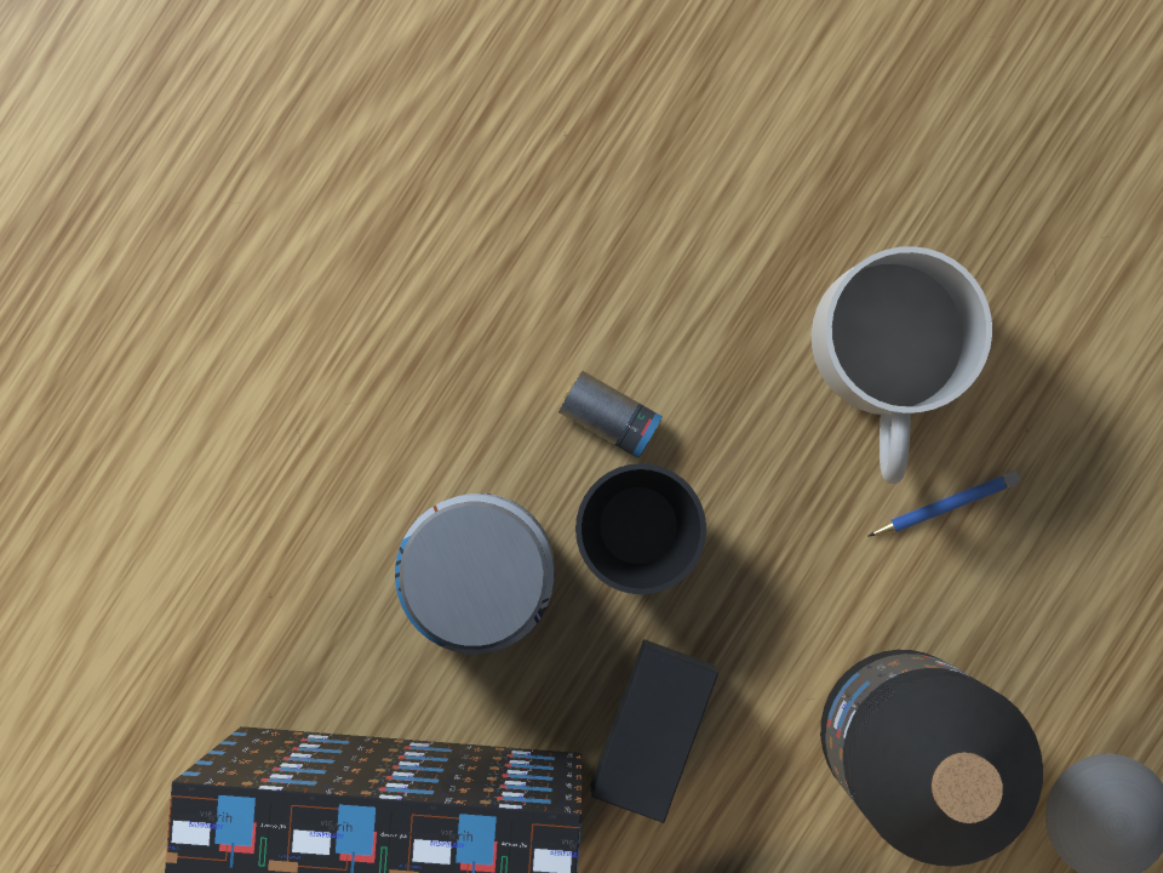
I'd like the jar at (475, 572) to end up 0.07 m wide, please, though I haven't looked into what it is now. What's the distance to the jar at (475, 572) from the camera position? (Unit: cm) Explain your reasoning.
Physical size ≈ 8.1 cm
Edges: (395, 573), (554, 573)
Size in the image = 554 − 395 = 159 px
Focal length ≈ 3330 px
Depth = focal length × physical size ÷ size in the image = 3330 × 8.1 ÷ 159 = 169.6 cm
